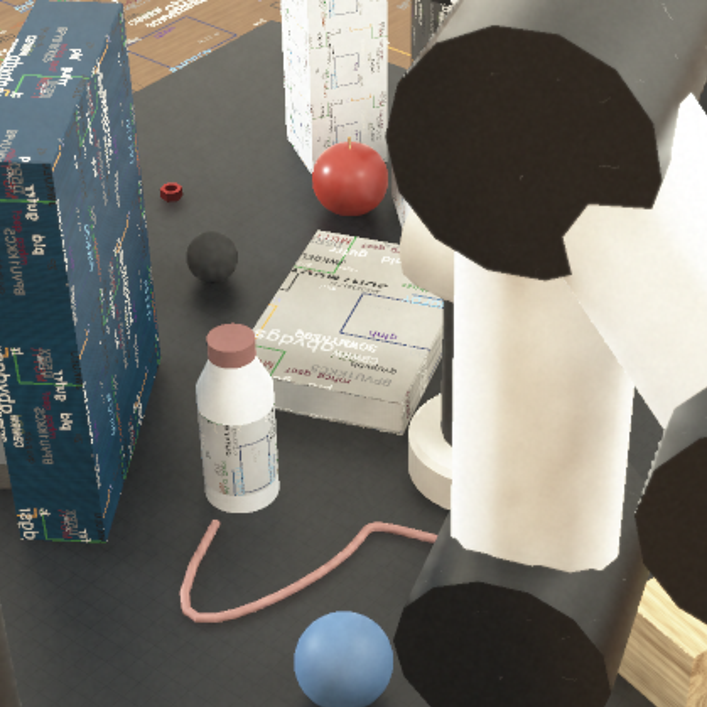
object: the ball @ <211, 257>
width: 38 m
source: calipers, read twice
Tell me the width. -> I think there's been a mix-up: it looks like 38 mm, not 38 m.
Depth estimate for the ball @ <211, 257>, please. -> 1292 mm.
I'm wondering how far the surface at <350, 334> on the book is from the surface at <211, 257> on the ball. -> 144 mm.
